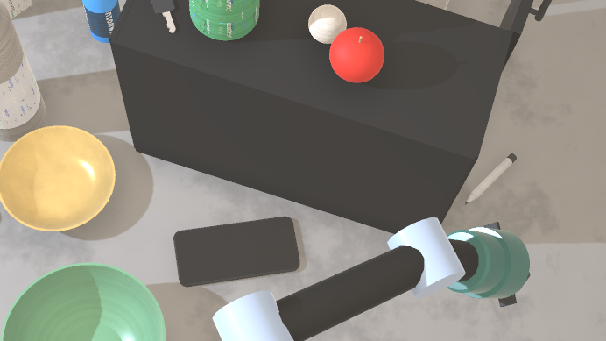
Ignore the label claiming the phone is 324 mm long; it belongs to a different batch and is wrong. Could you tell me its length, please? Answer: 159 mm.
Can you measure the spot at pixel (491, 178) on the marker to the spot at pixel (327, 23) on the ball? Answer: 415 mm.
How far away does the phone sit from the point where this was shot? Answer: 1318 mm.
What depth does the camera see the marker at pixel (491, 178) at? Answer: 1402 mm.
